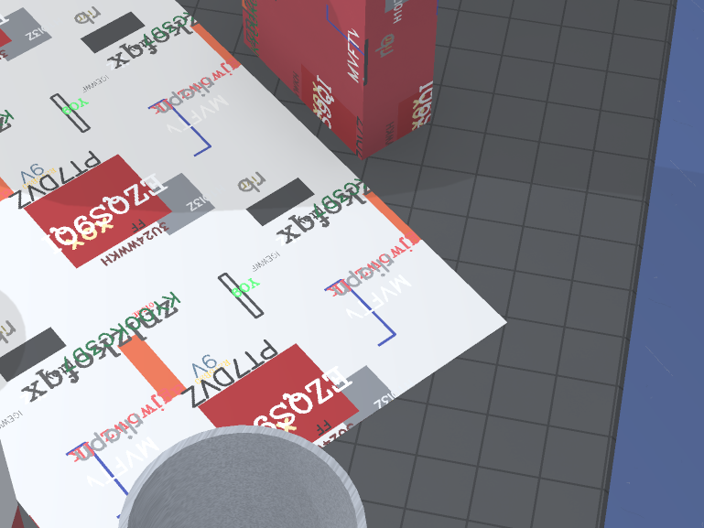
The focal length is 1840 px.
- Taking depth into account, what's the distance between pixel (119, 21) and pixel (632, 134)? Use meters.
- approx. 0.251 m
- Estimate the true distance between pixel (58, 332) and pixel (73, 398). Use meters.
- approx. 0.034 m
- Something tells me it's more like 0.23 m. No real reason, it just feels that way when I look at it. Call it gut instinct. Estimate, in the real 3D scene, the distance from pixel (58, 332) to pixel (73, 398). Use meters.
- approx. 0.034 m
